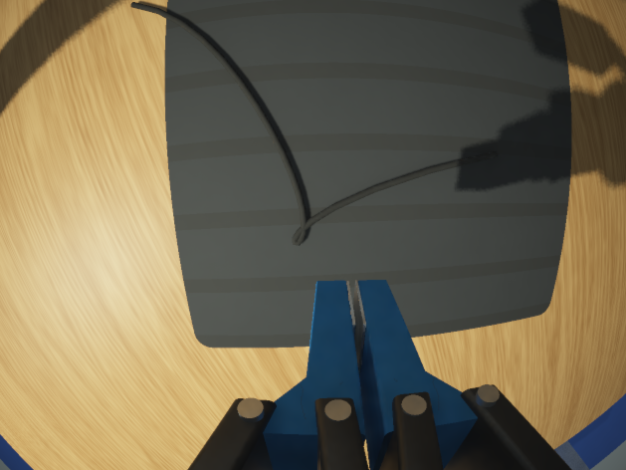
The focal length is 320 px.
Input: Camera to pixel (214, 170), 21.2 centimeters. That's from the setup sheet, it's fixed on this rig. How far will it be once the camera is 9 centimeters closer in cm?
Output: Going by the figure you gave, it's 12.2 centimeters.
